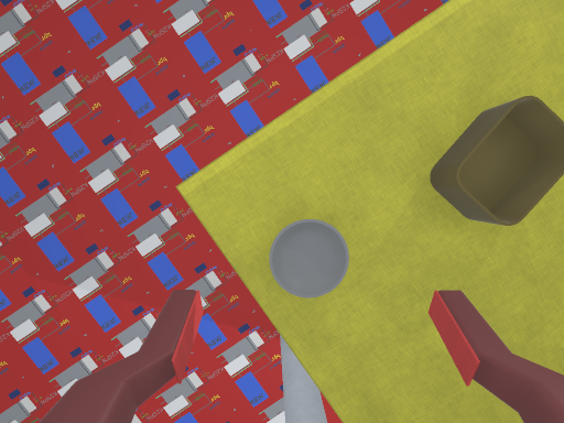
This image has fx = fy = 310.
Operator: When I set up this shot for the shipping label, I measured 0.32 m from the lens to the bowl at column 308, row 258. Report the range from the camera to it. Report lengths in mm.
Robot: 320 millimetres.
